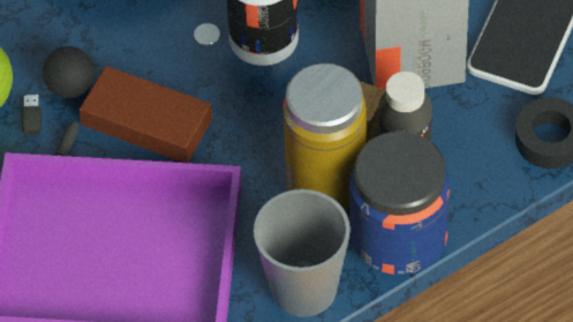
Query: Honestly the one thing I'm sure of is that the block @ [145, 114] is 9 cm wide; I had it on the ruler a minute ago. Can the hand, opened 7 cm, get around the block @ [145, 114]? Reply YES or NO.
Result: NO
